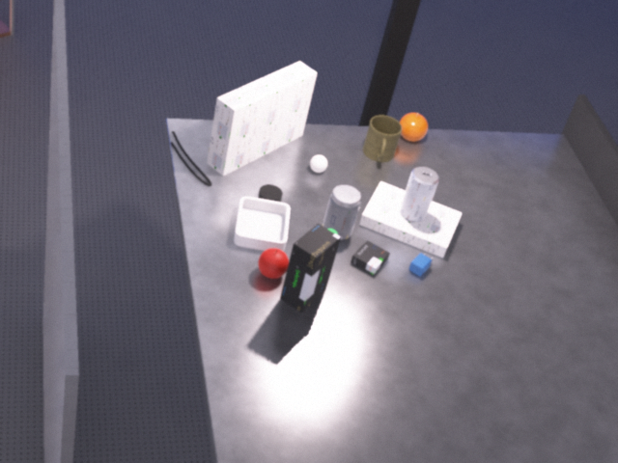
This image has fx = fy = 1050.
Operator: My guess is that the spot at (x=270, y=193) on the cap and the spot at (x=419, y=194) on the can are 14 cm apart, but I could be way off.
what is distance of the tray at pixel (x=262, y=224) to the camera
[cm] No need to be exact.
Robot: ~242 cm
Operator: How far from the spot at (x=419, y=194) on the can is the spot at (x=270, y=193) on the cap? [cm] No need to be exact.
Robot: ~35 cm
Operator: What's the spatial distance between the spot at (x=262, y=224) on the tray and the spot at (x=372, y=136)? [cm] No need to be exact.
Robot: ~42 cm
